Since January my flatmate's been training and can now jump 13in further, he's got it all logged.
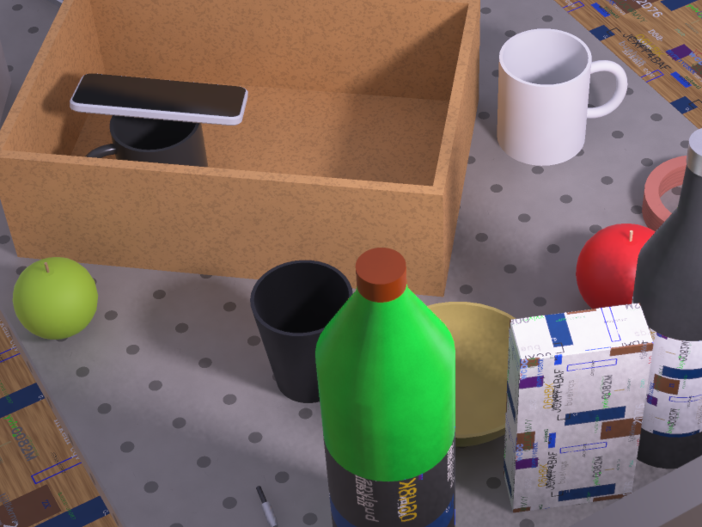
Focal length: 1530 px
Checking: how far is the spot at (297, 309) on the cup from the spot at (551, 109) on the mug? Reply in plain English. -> The Euclidean distance from the spot at (297, 309) on the cup to the spot at (551, 109) on the mug measures 12.1in.
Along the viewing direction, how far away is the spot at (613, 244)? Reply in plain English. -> Along the camera's viewing axis, the spot at (613, 244) is 48.7in out.
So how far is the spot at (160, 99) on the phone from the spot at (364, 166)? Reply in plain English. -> The vector from the spot at (160, 99) on the phone to the spot at (364, 166) has a length of 7.9in.
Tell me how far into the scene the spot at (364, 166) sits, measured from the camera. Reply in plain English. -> The depth of the spot at (364, 166) is 55.9in.
